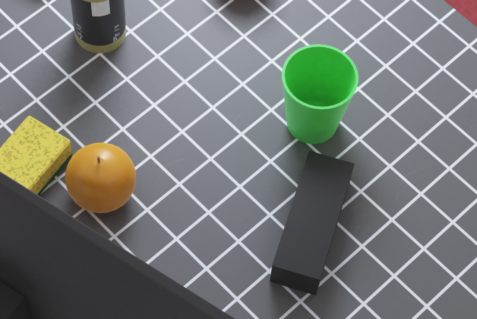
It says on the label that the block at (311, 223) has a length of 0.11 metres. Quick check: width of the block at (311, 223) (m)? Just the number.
0.04
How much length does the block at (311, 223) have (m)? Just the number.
0.11
